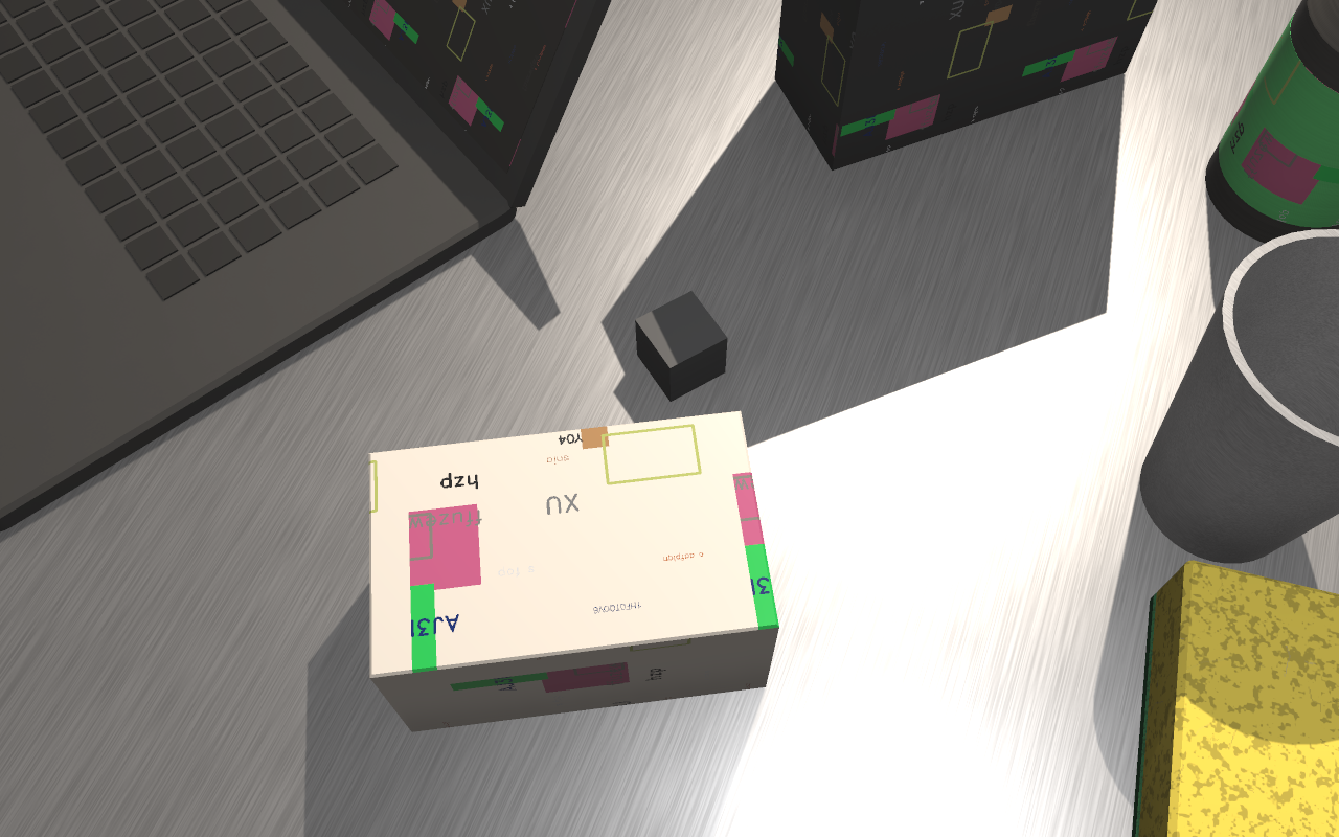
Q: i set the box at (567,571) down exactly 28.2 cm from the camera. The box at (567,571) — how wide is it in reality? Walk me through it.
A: Depth ~ 28.2 cm (as stated)
Edge pixels: (369, 595), (765, 549)
Size in the image = sqrt((765 - 369)**2 + (595 - 549)**2) = 399 px
Focal length ~ 1190 px
Actual size = depth * size in the image / focal length = 28.2 * 399 / 1190 = 9.5 cm
